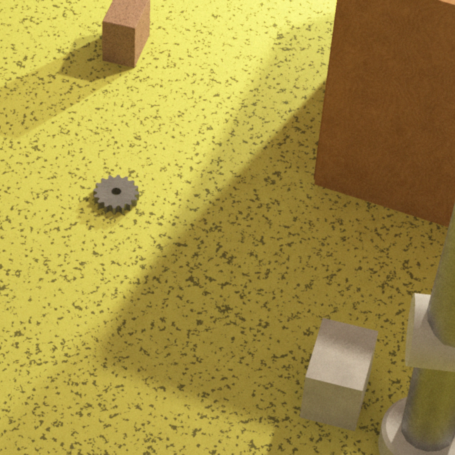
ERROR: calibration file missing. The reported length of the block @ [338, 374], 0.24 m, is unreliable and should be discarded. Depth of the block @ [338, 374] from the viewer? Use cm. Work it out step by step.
Actual size ≈ 10.2 cm
Opposite edges: (325, 423), (350, 324)
Size in pixels = √((350 − 325)² + (423 − 324)²) = 102 px
Focal length ≈ 1700 px
Distance from the camera = focal length × actual size / size in pixels = 1700 × 10.2 / 102 = 170.0 cm
